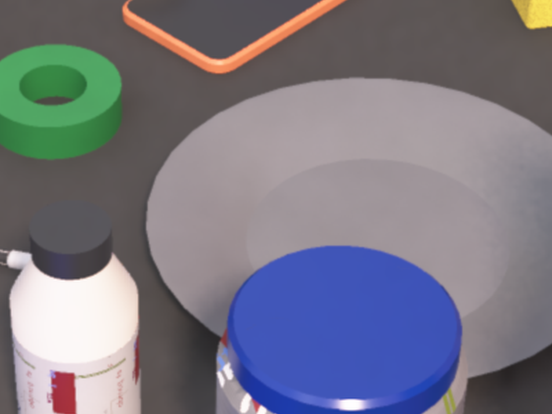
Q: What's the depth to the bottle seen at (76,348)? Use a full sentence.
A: The range from the camera to the bottle seen at (76,348) is 0.753 m.
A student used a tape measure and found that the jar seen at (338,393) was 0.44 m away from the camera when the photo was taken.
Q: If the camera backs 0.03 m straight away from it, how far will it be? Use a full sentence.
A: Going by the figure you gave, it's 0.47 m.
